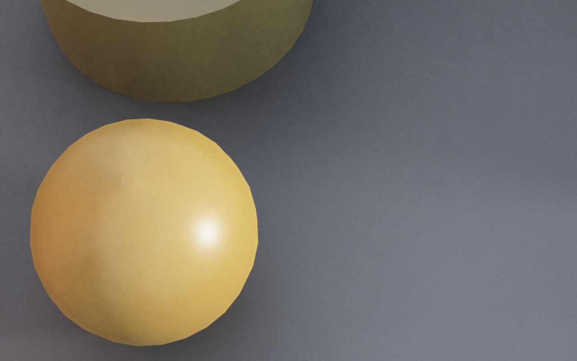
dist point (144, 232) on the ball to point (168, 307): 23mm
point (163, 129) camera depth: 324mm
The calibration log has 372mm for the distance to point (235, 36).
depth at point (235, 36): 372mm
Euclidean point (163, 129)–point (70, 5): 64mm
